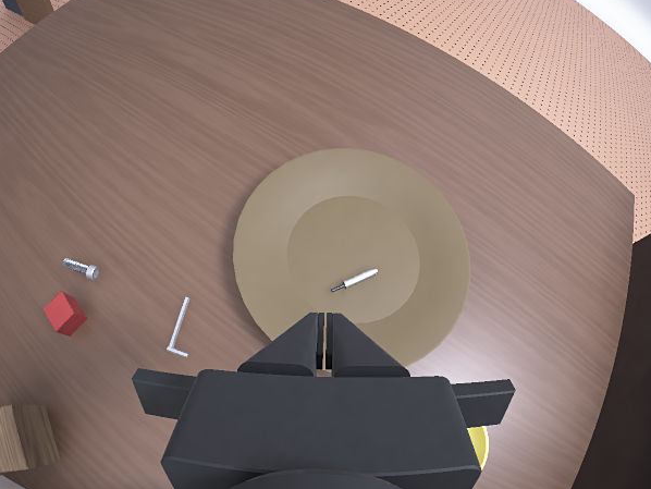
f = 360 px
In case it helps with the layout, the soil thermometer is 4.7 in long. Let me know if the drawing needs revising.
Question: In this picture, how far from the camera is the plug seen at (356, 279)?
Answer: That's 13.5 in.

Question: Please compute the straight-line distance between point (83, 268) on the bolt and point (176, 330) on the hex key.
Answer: About 4.9 in, straight-line.

